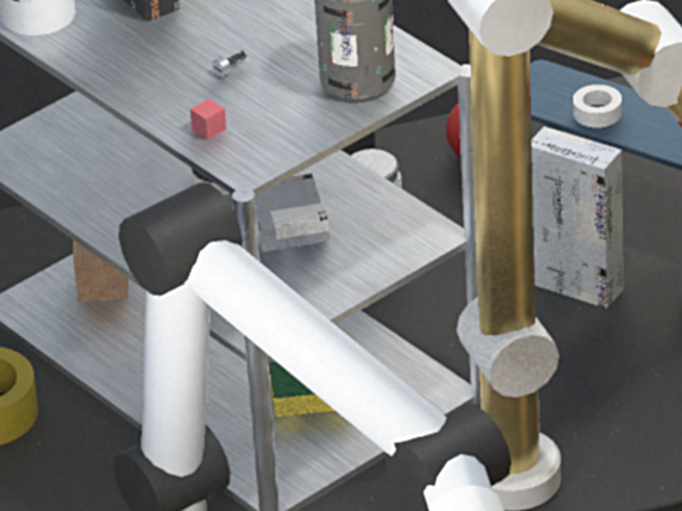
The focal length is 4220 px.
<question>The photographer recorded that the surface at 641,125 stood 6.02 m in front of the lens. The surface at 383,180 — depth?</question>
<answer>Approximately 5.88 m</answer>
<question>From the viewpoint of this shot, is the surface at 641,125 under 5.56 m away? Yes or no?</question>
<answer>No</answer>
